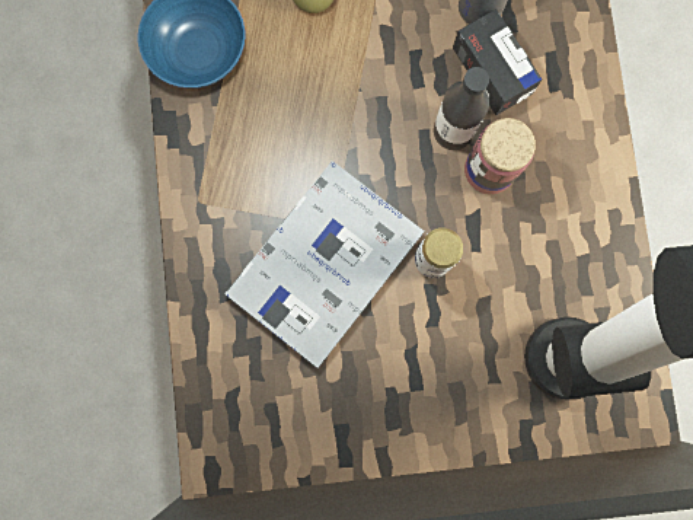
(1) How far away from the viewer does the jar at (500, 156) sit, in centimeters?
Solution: approx. 106.7 centimetres
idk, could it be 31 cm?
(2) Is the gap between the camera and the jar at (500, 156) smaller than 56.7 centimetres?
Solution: no
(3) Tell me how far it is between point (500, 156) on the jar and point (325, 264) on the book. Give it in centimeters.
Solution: approx. 28.9 centimetres
